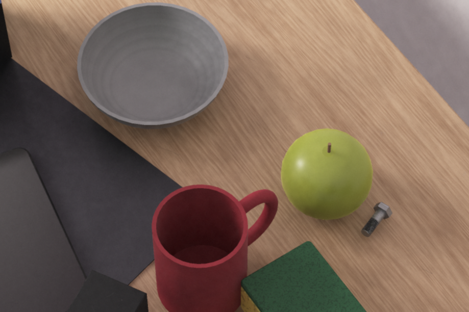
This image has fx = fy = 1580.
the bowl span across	119 millimeters
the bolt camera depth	1193 millimeters
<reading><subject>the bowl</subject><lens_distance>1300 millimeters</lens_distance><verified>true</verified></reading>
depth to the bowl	1300 millimeters
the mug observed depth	1197 millimeters
